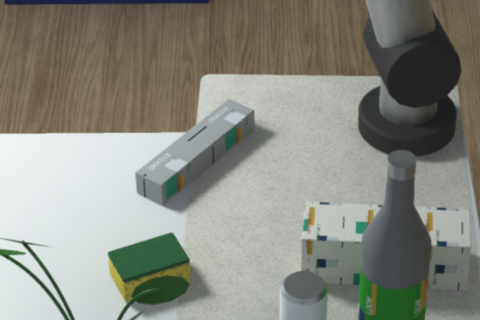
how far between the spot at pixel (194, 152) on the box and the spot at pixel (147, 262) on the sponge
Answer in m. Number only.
0.22
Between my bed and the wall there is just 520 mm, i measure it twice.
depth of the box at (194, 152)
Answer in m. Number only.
2.02
